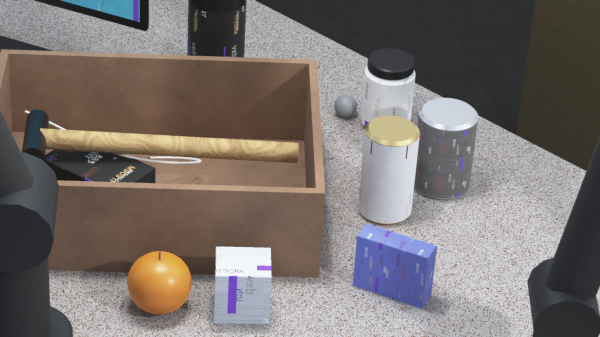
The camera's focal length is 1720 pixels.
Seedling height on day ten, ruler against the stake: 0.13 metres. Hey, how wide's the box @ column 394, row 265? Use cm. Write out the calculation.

Depth ≈ 196.7 cm
Opposite edges: (355, 253), (432, 278)
Size in pixels = √((432 - 355)² + (278 - 253)²) = 81 px
Physical size = depth × size in pixels / focal length = 196.7 × 81 / 1720 = 9.3 cm
